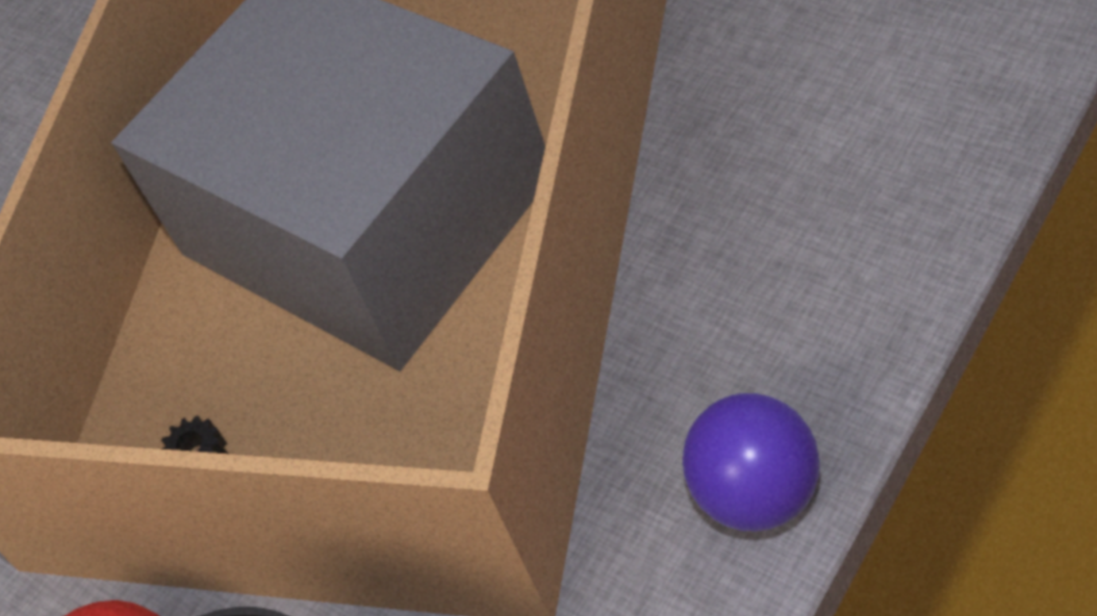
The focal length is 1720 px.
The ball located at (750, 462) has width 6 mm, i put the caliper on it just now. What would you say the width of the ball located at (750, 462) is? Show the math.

6 mm can't be right, so I'll go by the picture.
Depth ≈ 70.1 cm
Edges: (682, 462), (819, 462)
Span in pixels = 819 - 682 = 137 px
Real span = depth * span in pixels / focal length = 70.1 * 137 / 1720 = 5.6 cm
